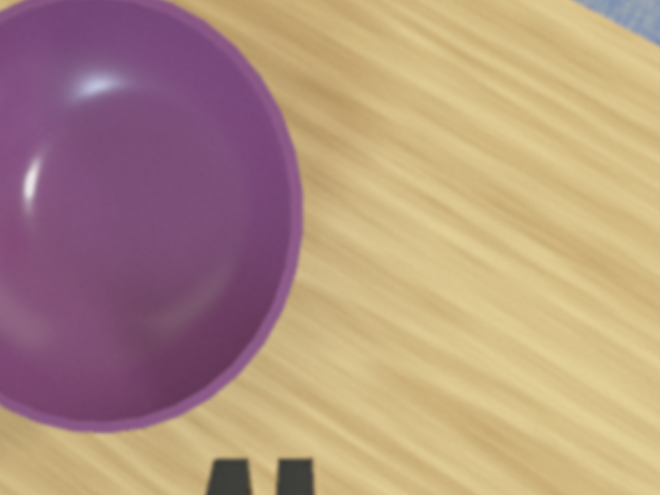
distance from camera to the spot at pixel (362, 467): 22.7 cm
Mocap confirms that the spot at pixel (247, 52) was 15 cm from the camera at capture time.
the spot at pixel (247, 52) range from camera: 15 cm
